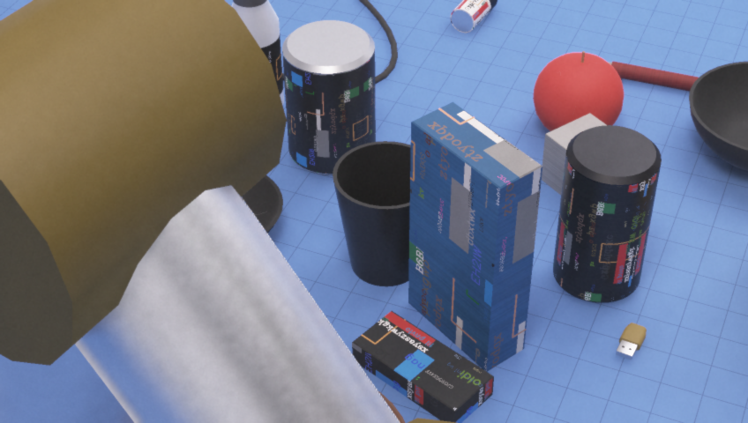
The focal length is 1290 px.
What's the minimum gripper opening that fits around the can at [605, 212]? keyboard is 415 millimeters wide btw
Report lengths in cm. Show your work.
Depth ≈ 92.0 cm
Edges: (560, 207), (650, 220)
Size in the image = √((650 - 560)² + (220 - 207)²) = 91 px
Real size = depth · size in the image / focal length = 92.0 · 91 / 1290 = 6.5 cm
